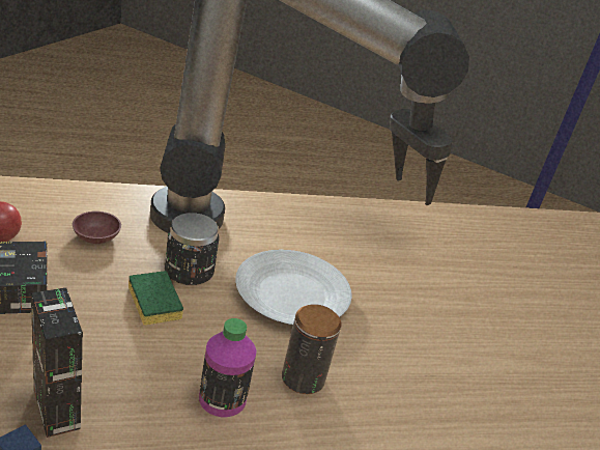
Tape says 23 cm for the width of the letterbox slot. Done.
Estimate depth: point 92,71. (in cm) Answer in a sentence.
In camera coordinates, point 92,71 has a depth of 399.2 cm.
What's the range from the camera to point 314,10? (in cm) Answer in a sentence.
The z-distance from the camera to point 314,10 is 110.2 cm.
